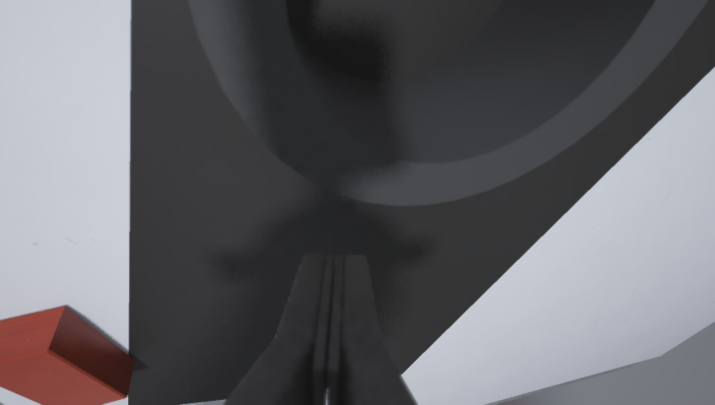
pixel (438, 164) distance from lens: 0.089 m
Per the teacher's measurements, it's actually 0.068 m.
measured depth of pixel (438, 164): 0.068 m
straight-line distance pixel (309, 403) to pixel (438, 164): 0.048 m
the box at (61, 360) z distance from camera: 0.115 m
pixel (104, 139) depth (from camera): 0.086 m
